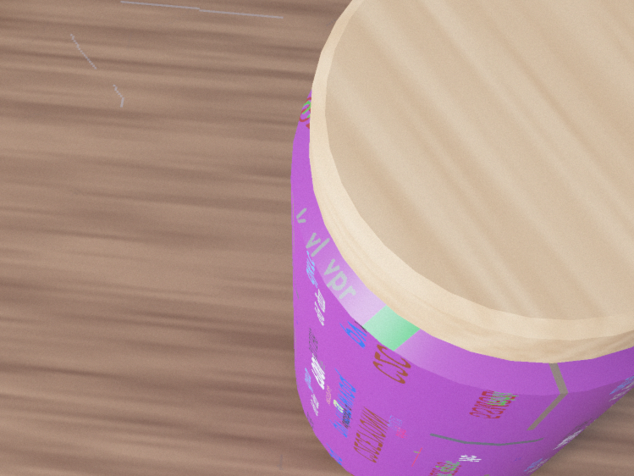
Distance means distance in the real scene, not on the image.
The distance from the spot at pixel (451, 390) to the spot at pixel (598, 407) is 30 millimetres.
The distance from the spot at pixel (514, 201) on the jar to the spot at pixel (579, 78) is 21 millimetres.
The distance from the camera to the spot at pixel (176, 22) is 311 millimetres.
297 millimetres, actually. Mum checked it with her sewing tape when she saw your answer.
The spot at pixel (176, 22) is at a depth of 297 millimetres.
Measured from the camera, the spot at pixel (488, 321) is 132 millimetres away.
